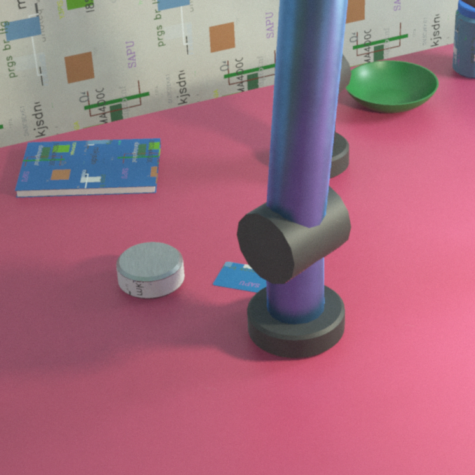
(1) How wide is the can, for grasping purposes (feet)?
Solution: about 0.3ft
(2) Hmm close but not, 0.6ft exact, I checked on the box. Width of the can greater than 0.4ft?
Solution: yes
